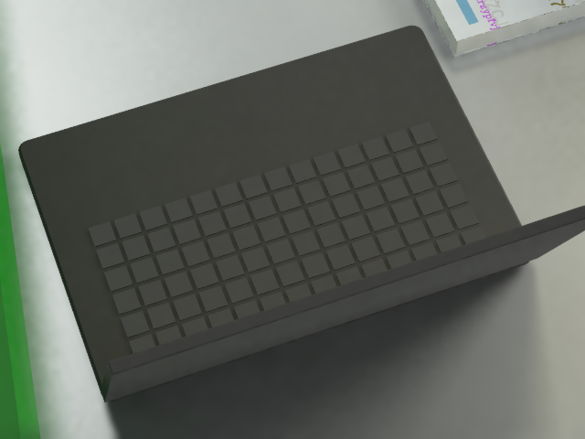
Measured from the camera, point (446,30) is 1275 millimeters away.
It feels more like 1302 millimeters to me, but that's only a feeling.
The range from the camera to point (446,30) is 1275 millimeters.
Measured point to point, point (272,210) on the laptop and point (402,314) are 119 millimeters apart.
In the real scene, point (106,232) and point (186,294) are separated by 76 millimeters, point to point.
